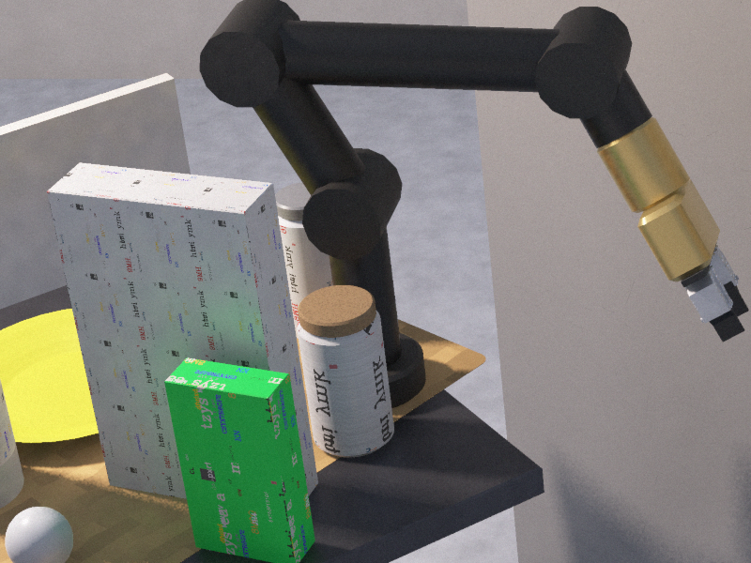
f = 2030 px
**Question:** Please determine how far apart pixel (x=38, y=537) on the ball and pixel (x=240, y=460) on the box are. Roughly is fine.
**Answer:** 0.2 m

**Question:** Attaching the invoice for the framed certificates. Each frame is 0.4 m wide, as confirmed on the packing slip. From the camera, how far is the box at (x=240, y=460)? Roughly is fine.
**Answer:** 1.6 m

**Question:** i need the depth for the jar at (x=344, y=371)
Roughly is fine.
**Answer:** 1.8 m

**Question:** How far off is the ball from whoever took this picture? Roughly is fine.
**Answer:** 1.7 m

